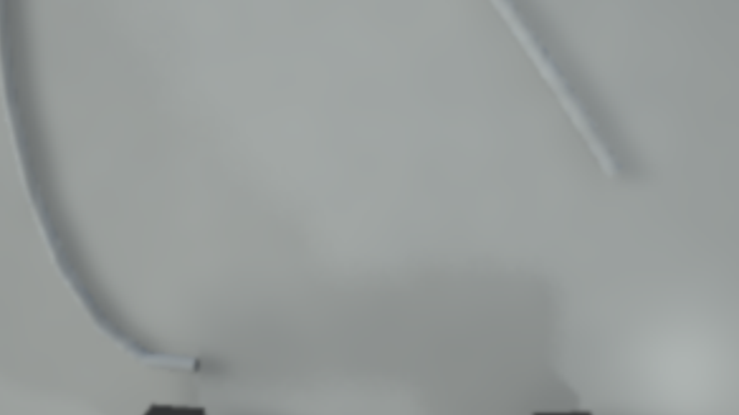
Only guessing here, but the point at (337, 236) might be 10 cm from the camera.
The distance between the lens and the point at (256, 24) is 13 cm.
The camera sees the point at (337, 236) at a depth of 13 cm.
